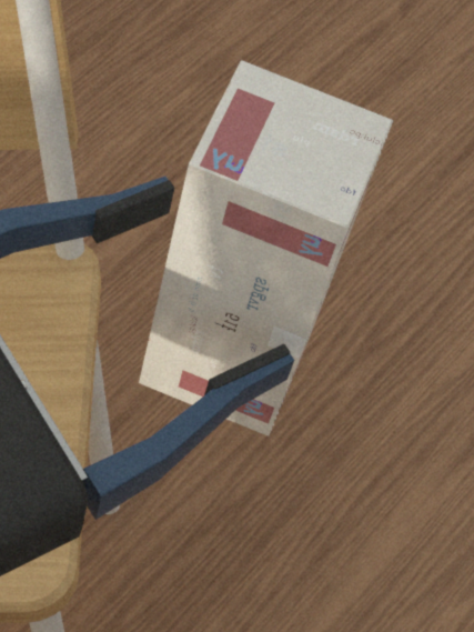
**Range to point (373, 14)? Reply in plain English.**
The depth of point (373, 14) is 253.2 cm.

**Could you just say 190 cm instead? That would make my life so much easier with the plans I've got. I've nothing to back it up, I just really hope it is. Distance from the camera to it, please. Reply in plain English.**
Point (373, 14) has a depth from the camera of 253.2 cm.

